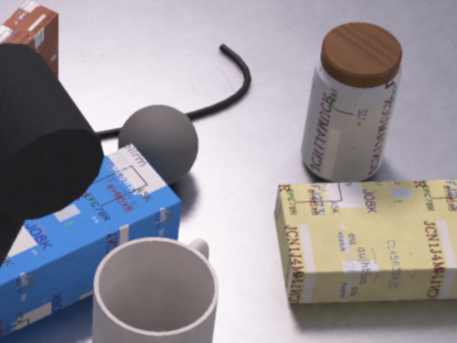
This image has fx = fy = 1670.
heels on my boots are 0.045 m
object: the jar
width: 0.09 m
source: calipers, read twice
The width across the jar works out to 0.09 m.
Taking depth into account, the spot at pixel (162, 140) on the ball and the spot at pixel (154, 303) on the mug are 0.2 m apart.
